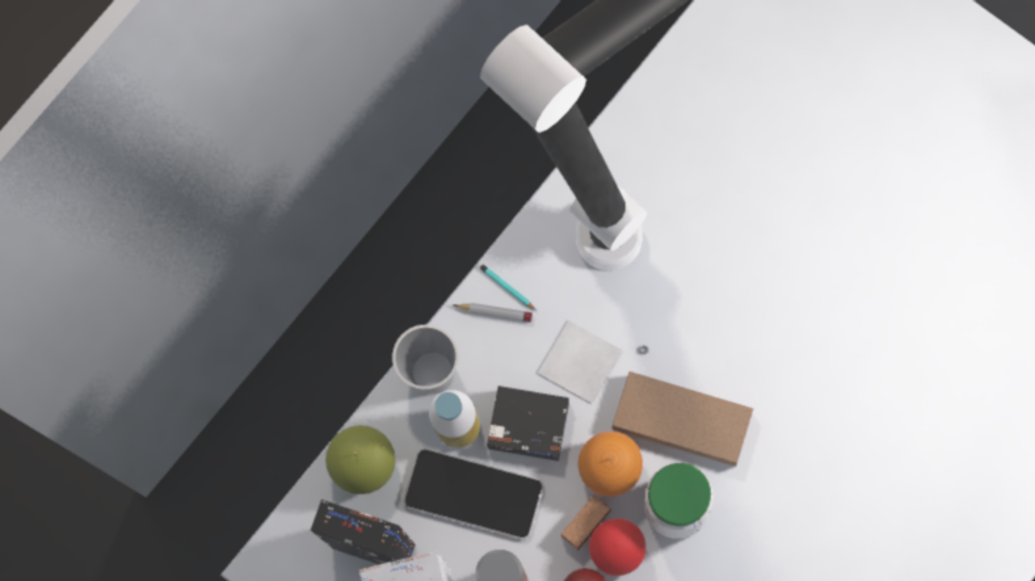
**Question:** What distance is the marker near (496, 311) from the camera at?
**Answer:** about 2.32 m

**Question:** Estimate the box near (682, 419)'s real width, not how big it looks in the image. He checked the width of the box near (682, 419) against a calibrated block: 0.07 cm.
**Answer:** That 0.07 cm doesn't fit this picture. I'd estimate 0.07 m.

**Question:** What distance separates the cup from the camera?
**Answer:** about 2.32 m

